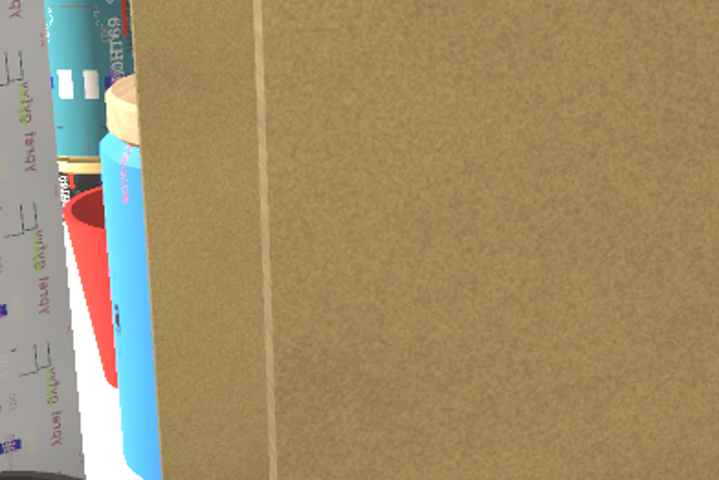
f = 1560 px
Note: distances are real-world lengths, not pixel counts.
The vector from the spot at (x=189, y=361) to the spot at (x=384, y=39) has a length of 27 cm.
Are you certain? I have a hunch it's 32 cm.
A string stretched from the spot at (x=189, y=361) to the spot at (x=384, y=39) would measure 27 cm.
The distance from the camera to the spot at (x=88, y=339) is 72 cm.
